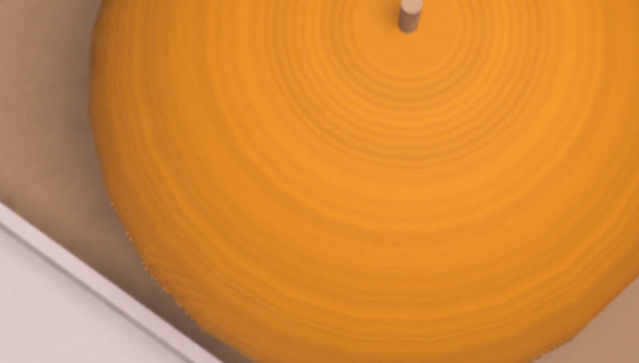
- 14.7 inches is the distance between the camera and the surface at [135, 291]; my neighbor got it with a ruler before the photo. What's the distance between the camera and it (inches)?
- The z-distance from the camera to the surface at [135, 291] is 14.7 inches.
